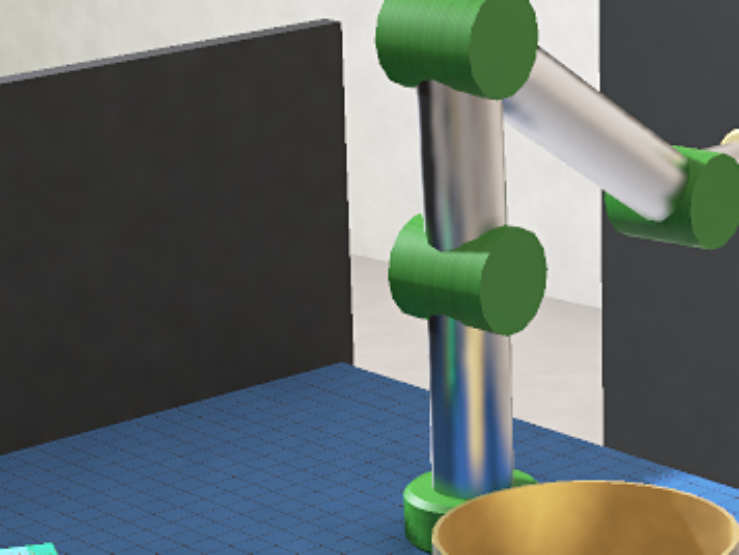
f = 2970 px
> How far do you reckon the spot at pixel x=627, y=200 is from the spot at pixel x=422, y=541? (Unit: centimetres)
About 31cm apart.
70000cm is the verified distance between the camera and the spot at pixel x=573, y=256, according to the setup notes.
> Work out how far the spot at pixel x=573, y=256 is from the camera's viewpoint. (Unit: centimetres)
It looks closer to 472cm, so I'd double-check that 70000cm.
